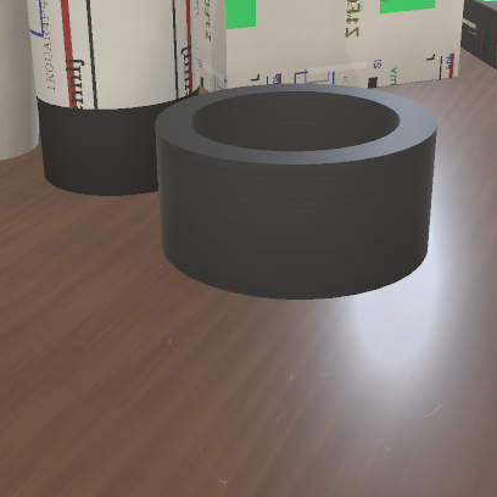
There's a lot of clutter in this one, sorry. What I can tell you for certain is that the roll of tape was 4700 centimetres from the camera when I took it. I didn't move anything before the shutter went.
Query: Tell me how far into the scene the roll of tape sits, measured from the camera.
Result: About 28 centimetres, going by the photo. Is 4700 centimetres a typo?
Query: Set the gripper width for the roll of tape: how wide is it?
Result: 9.5 centimetres.
